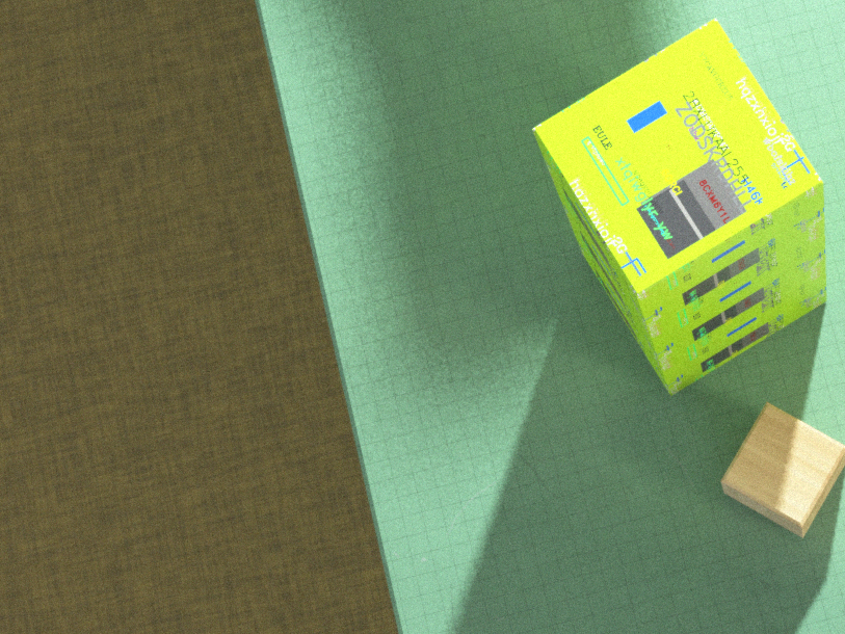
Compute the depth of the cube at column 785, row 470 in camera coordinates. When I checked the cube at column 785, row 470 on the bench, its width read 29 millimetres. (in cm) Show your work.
Physical size ≈ 2.9 cm, as given
Opposite edges: (741, 444), (828, 494)
Size in pixels = √((828 − 741)² + (494 − 444)²) = 100 px
Focal length ≈ 2840 px
Depth = focal length × physical size / size in pixels = 2840 × 2.9 / 100 = 82.4 cm
